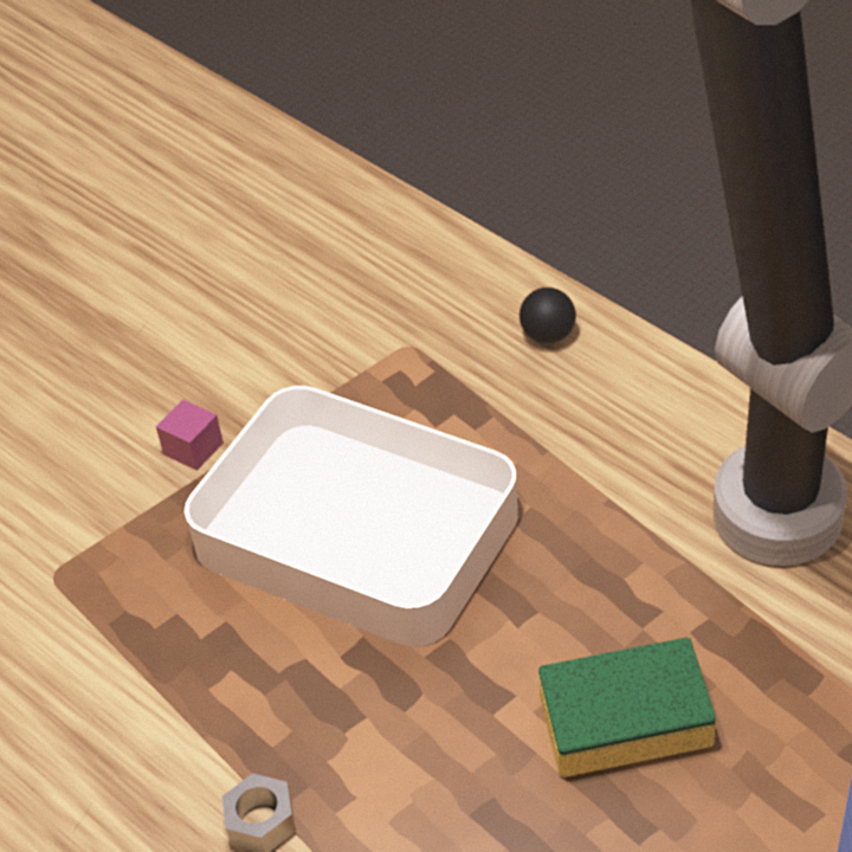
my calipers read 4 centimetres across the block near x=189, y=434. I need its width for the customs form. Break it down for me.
Physical size = 4.0 cm, as given
There's nothing to calculate: the width is 4.0 cm.
